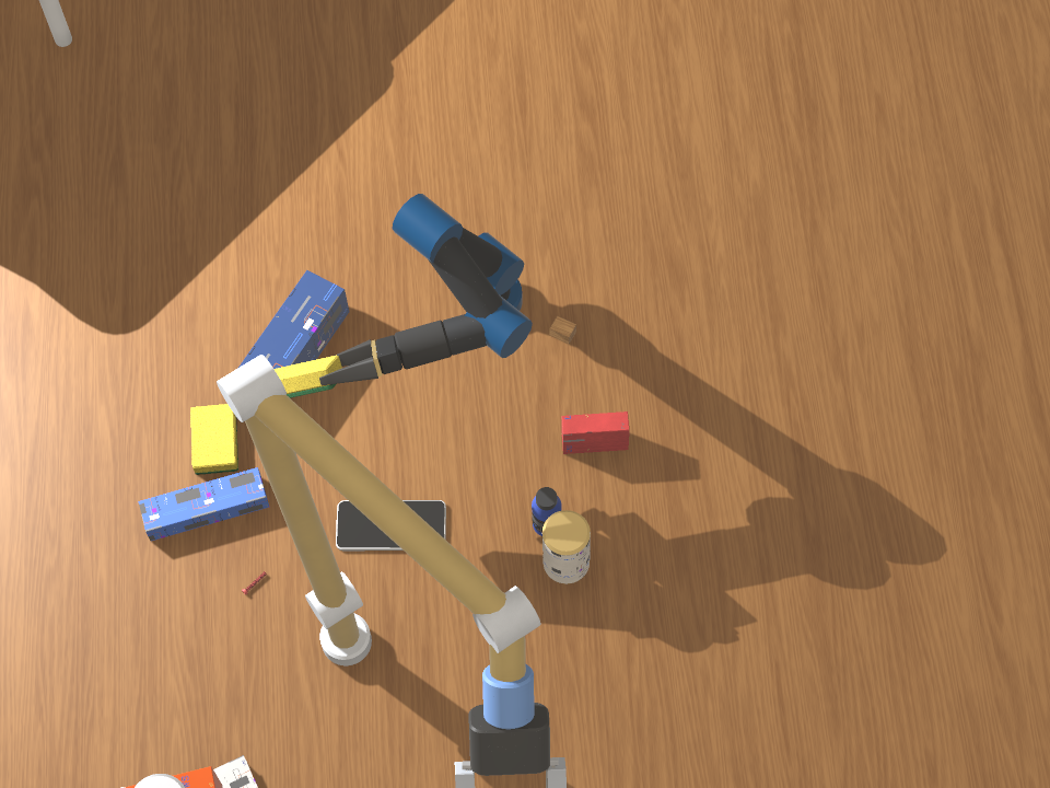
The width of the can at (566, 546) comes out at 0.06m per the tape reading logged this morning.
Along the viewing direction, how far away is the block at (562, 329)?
2.89m
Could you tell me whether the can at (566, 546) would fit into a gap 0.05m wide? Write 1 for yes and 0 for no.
0
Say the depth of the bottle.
2.71m
